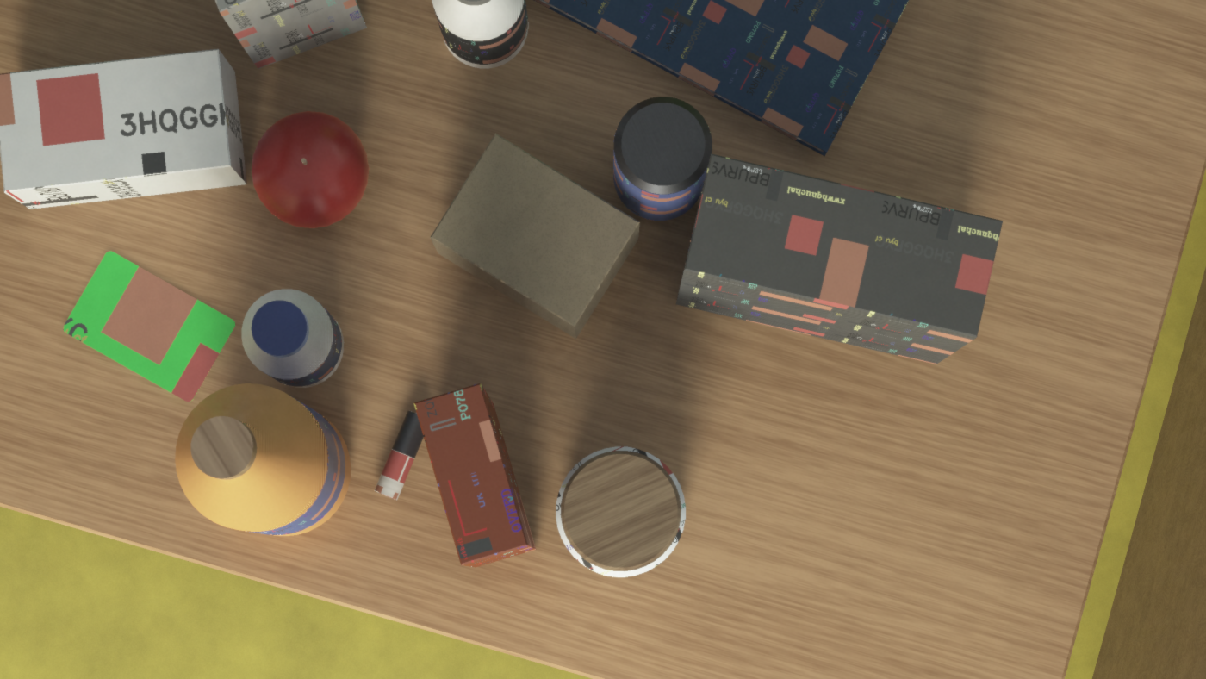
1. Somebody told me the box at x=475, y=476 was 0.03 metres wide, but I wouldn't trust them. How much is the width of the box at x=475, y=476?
0.04 metres wide.
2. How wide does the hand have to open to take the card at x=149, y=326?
It measures about 0.05 metres.
